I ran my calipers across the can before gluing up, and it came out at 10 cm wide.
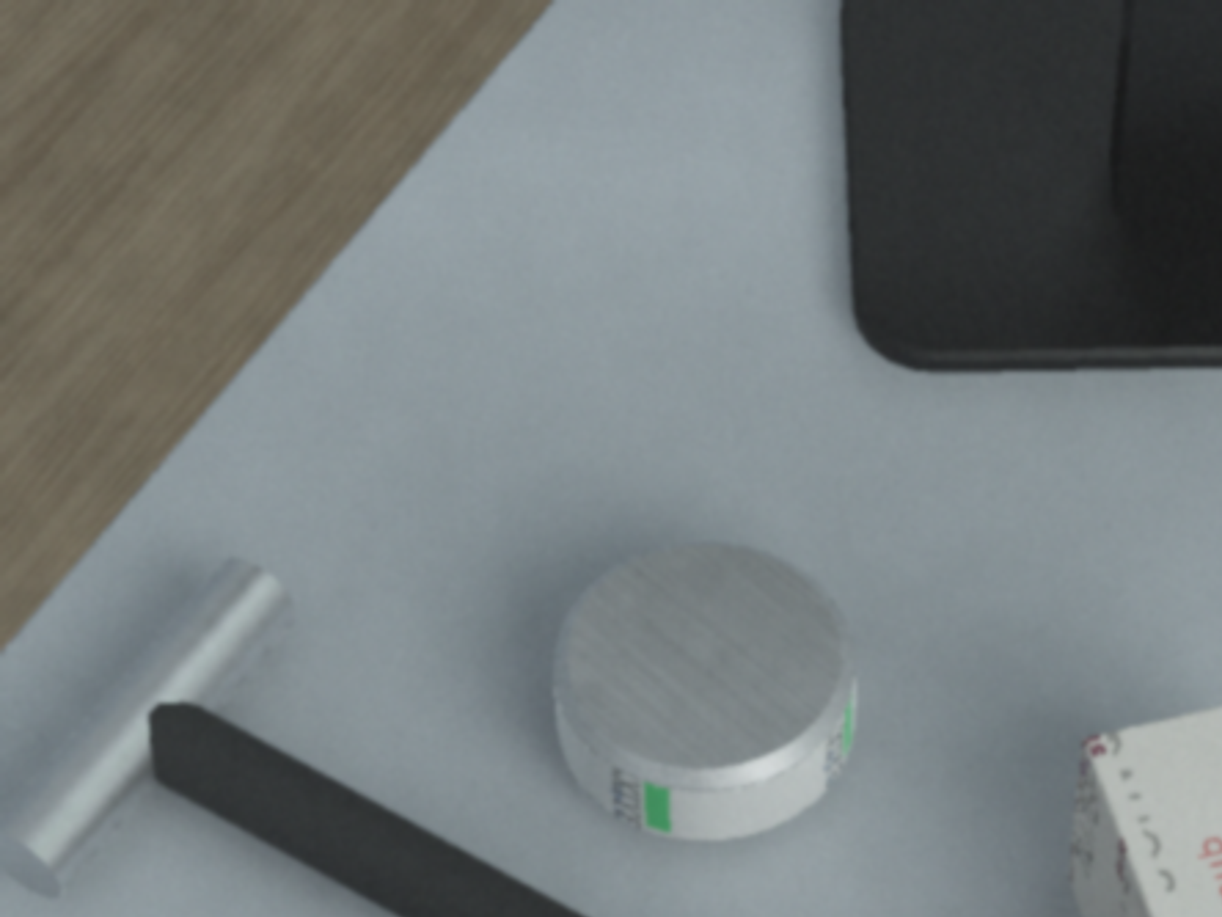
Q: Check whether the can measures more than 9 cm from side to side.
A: yep
